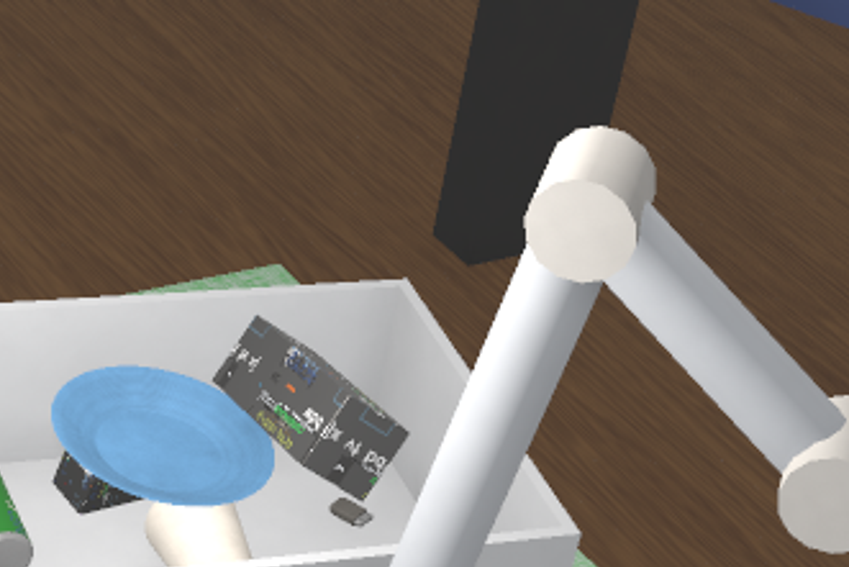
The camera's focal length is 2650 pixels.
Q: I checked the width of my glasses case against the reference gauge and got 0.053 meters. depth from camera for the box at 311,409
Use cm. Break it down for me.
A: Physical size ≈ 7.9 cm
Opposite edges: (280, 443), (339, 373)
Size in the image = √((339 - 280)² + (443 - 373)²) = 92 px
Depth = focal length × physical size / size in the image = 2650 × 7.9 / 92 = 227.6 cm
